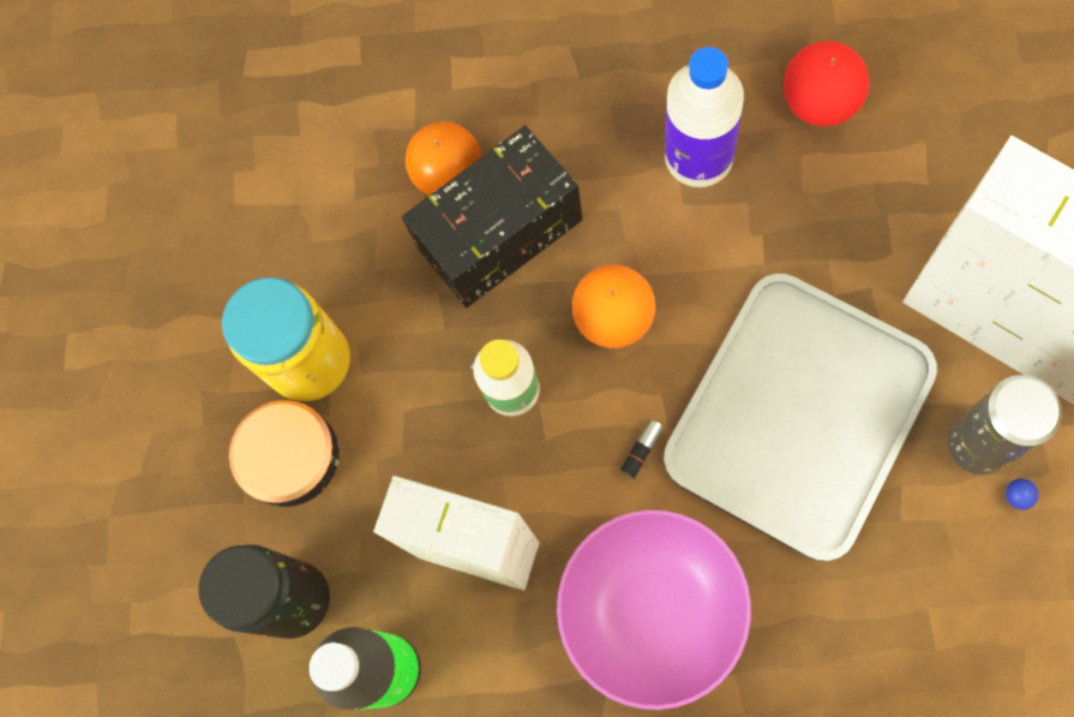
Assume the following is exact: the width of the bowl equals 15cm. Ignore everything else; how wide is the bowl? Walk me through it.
Actual span = 15.0 cm (from the question)
Answer: 15.0 cm
